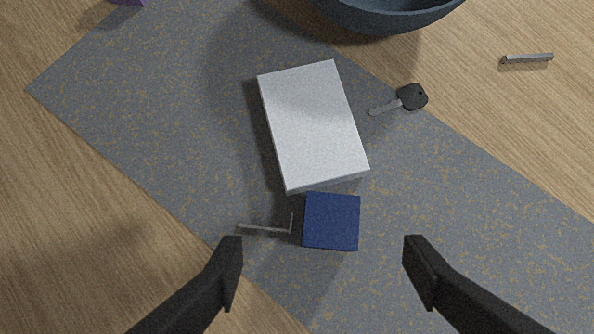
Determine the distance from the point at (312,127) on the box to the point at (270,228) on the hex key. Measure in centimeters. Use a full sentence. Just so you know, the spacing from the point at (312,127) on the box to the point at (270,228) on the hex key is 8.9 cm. As the crow flies, the point at (312,127) on the box to the point at (270,228) on the hex key is 8.9 cm.
